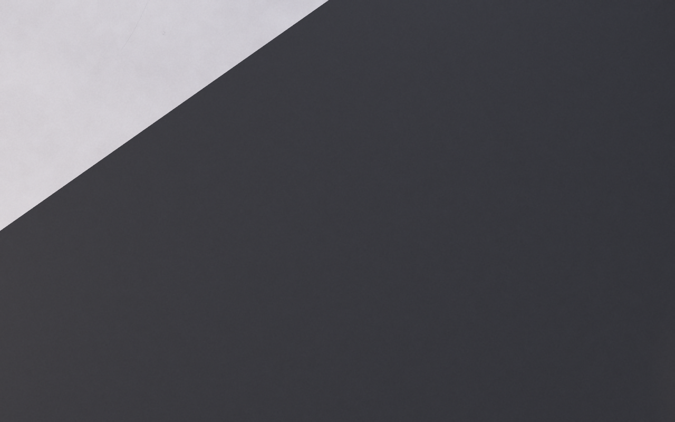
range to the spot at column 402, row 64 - 27.7 cm
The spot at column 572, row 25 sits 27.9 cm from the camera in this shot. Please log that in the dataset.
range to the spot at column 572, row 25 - 27.9 cm
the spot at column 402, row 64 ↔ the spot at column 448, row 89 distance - 1.2 cm
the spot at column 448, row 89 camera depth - 27.6 cm
